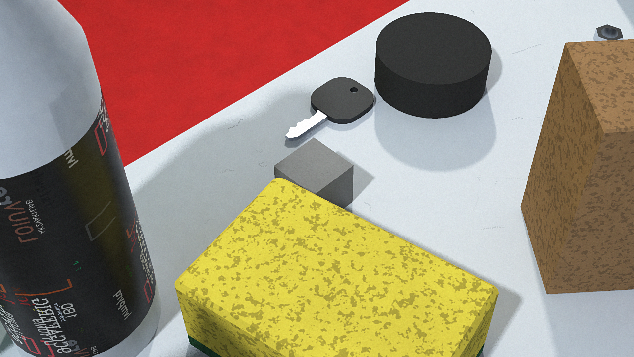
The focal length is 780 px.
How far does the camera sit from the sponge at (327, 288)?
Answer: 27.1cm
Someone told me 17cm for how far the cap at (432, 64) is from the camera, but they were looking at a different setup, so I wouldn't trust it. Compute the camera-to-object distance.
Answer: 37.9cm
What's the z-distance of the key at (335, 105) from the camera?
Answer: 38.8cm
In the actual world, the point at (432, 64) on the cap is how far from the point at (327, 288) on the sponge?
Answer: 15.2cm
